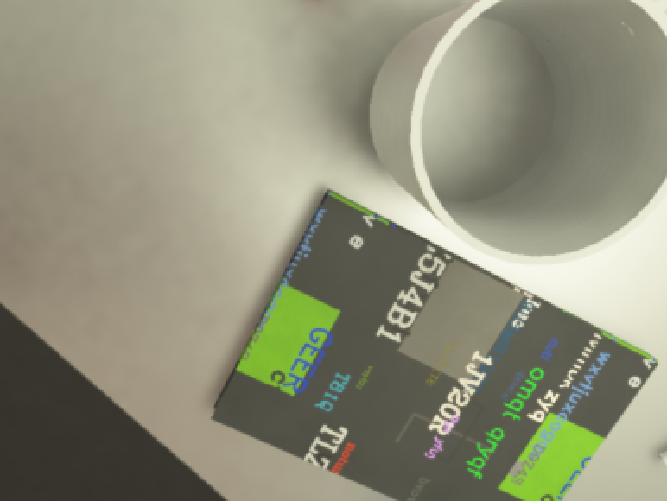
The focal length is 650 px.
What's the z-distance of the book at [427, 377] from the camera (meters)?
0.32 m
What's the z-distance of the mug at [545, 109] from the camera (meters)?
0.3 m
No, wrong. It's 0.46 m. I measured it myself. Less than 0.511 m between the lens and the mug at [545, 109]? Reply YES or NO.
YES
